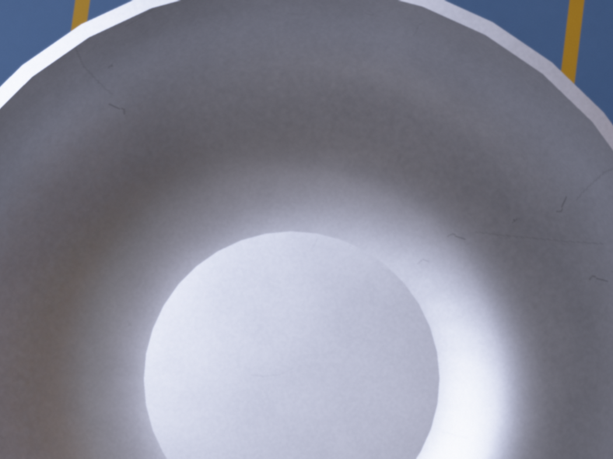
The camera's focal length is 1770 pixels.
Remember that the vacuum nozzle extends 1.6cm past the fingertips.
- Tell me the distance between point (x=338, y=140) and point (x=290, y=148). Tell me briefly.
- Going straight from point (x=338, y=140) to point (x=290, y=148) covers 1.1cm.
